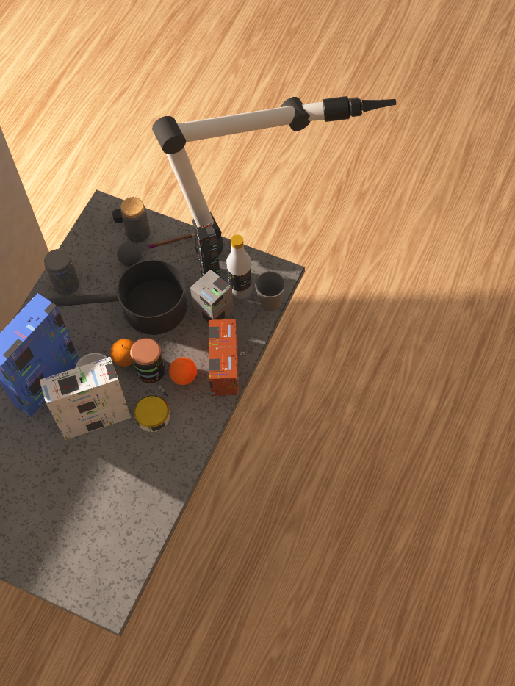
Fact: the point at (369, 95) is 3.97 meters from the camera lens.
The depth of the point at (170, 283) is 2.55 meters.
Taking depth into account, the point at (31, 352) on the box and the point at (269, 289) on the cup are 0.65 meters apart.
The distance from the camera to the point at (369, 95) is 3.97 meters.
